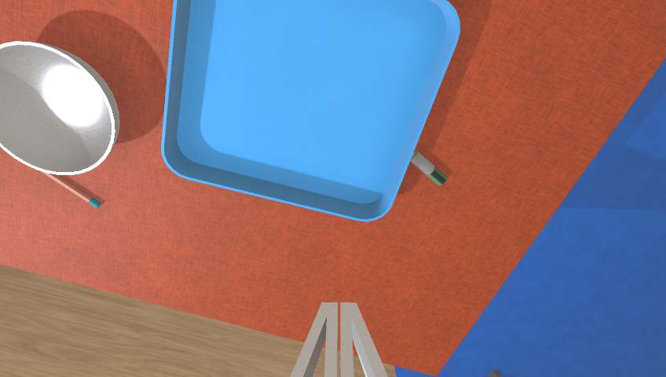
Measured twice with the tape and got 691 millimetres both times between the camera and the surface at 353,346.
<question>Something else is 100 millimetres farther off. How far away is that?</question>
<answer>791 millimetres.</answer>
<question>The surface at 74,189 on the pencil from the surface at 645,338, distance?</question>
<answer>About 2764 millimetres.</answer>
